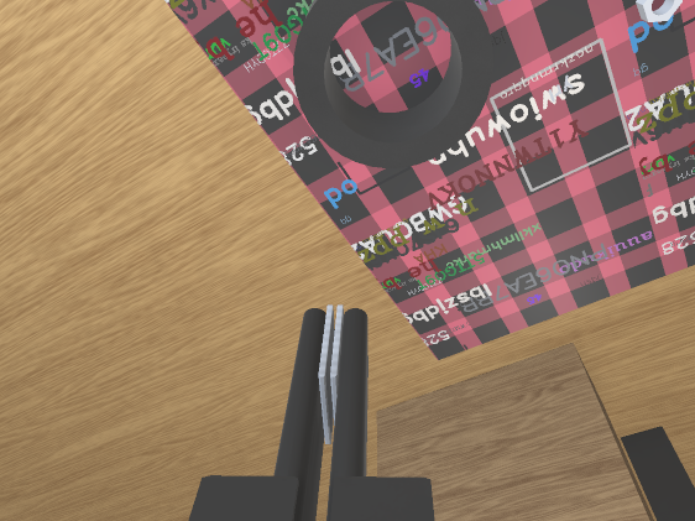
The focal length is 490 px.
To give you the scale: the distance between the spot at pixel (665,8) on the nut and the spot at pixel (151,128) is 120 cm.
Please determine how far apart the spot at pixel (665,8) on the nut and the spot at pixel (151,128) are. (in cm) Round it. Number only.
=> 120
